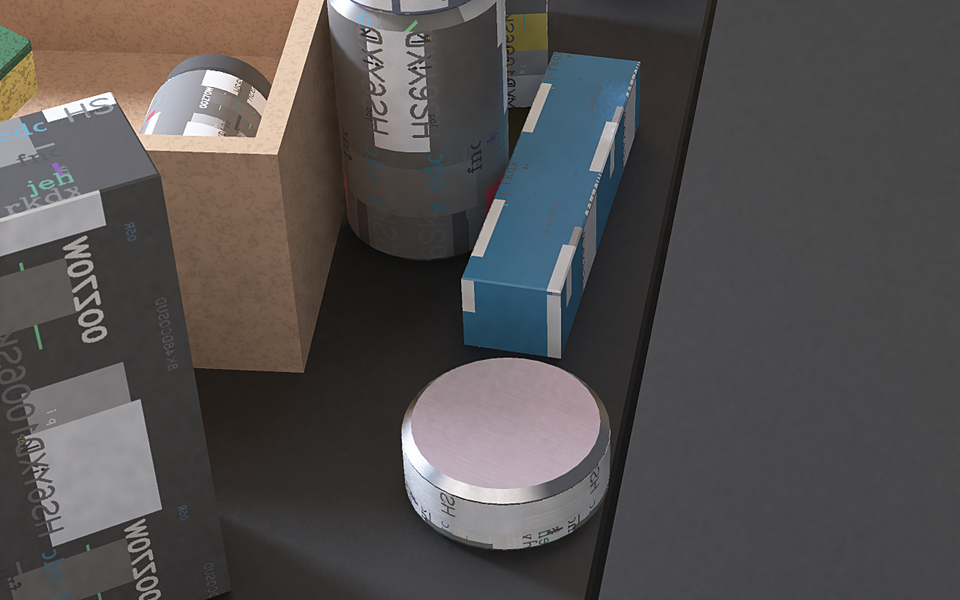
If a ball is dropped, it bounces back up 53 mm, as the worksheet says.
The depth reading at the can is 775 mm.
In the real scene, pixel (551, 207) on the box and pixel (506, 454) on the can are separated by 156 mm, point to point.
